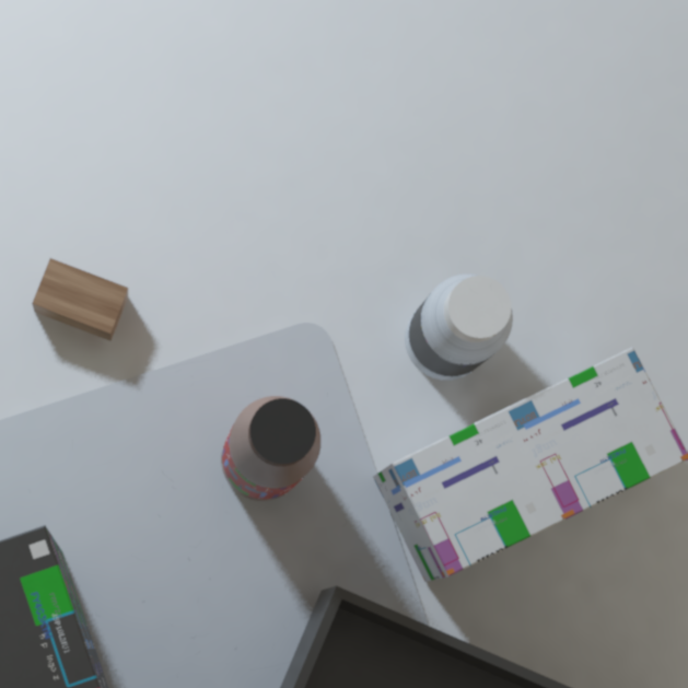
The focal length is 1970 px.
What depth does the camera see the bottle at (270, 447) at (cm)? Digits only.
88.6
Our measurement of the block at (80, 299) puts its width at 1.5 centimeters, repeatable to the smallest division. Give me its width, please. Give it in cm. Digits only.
1.5
